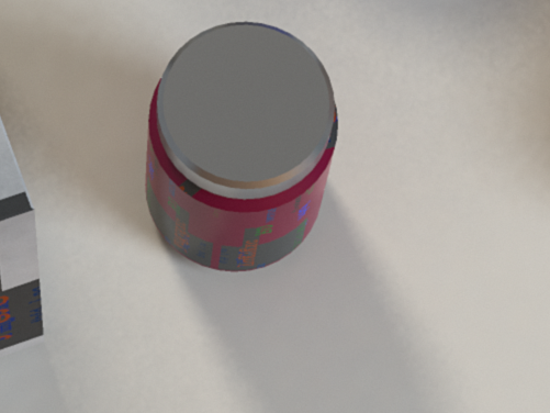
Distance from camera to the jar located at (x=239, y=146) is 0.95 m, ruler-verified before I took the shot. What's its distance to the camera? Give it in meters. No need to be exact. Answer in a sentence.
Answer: You said it's 0.95 m.
